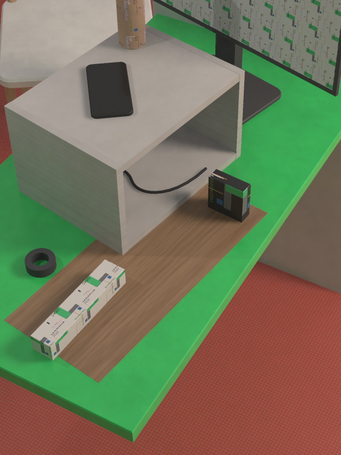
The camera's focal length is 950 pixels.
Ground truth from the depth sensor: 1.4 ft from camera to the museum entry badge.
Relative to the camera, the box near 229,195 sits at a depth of 5.8 ft.
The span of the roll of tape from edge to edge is 0.2 ft.
